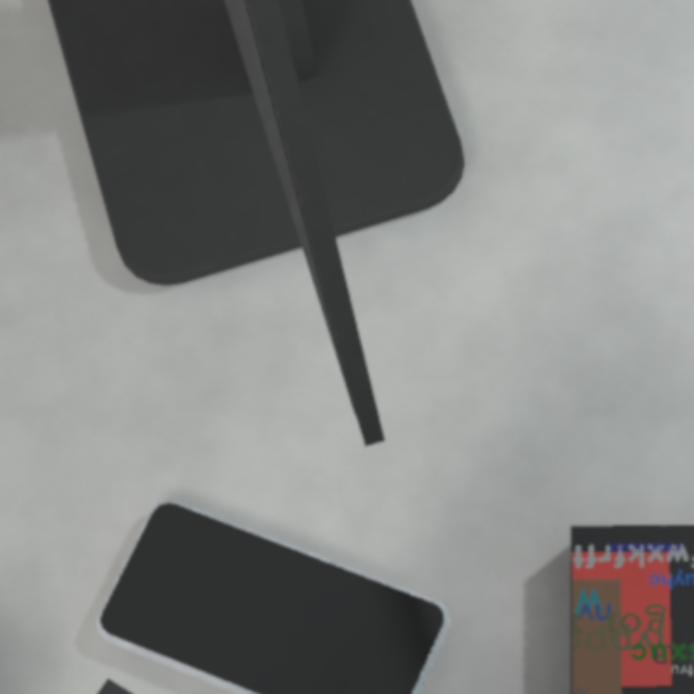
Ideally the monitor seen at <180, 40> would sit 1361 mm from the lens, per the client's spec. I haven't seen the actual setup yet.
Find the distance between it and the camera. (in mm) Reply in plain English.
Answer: That's 1176 millimeters.
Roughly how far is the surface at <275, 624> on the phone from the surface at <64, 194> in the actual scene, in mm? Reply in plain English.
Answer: It comes to 249 millimeters.
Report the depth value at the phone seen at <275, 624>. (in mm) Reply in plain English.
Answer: Looks like 1042 millimeters.
